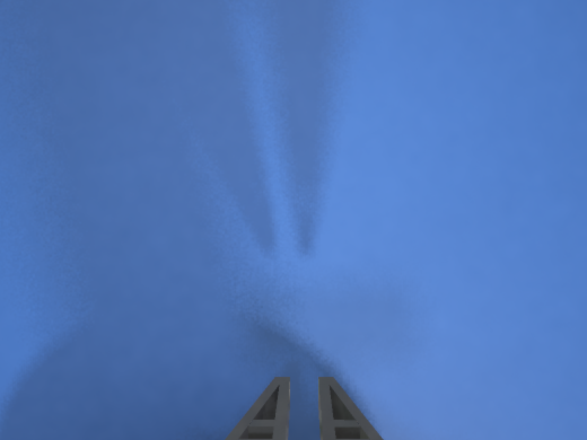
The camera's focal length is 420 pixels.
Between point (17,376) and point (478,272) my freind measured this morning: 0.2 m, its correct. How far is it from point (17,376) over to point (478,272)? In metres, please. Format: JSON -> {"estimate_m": 0.2}
